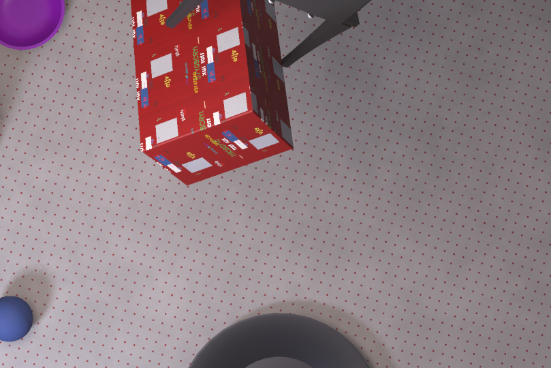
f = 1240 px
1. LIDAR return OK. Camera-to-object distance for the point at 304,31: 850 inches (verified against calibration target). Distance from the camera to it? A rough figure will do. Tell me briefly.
I think there's been a mix-up: it looks like 48 inches, not 850 inches.
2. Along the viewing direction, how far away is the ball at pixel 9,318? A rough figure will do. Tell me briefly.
Roughly 45 inches from the viewpoint.
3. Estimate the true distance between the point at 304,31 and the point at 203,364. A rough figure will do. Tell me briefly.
Just about 13 inches.
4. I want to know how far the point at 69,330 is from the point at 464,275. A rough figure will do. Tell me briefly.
~15 inches
